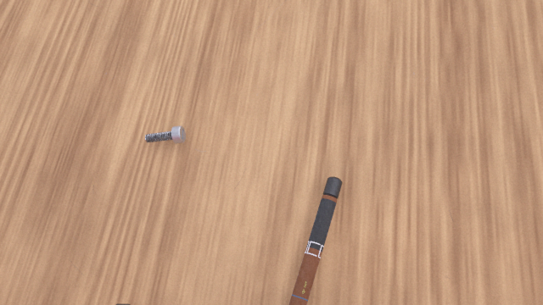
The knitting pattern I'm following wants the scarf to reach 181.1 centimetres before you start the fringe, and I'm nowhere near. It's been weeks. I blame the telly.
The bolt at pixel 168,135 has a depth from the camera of 23.1 centimetres.
